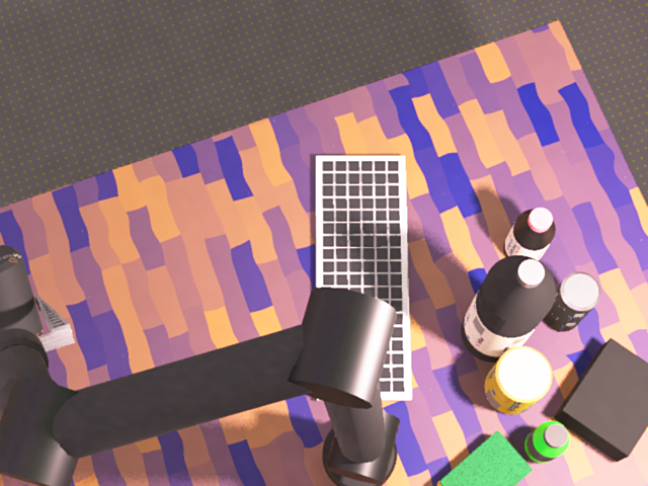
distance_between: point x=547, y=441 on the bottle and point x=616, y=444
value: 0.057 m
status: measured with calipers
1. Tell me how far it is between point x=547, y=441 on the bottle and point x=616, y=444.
Straight line: 0.057 m.
